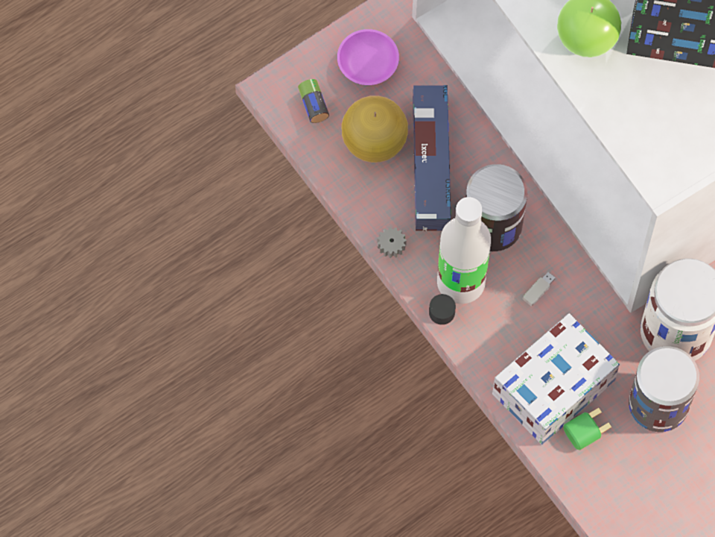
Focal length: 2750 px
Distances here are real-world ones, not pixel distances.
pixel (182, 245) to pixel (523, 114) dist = 0.97 metres
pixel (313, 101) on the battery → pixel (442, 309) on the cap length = 0.32 metres
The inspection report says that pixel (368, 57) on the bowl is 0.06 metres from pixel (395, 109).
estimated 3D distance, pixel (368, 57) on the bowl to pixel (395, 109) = 0.06 metres
